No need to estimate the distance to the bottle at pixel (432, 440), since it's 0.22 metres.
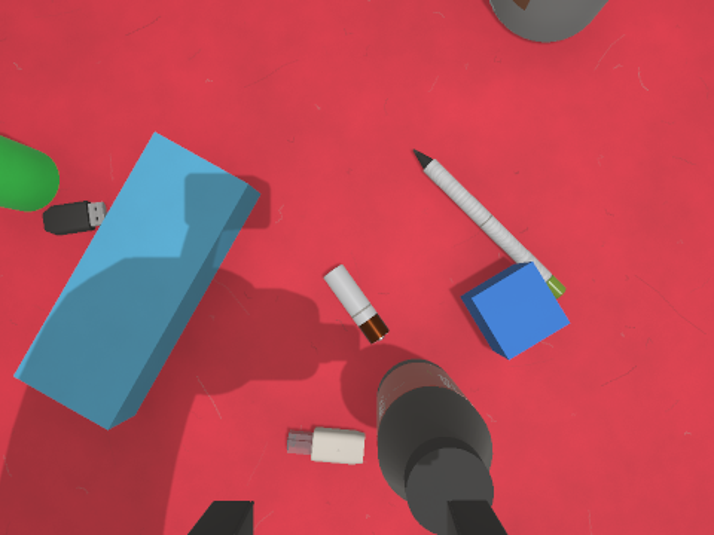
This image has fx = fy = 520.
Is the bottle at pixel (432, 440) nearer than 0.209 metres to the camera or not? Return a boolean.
False

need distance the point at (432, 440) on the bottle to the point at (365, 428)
0.164 metres

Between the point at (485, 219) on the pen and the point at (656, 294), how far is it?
0.138 metres

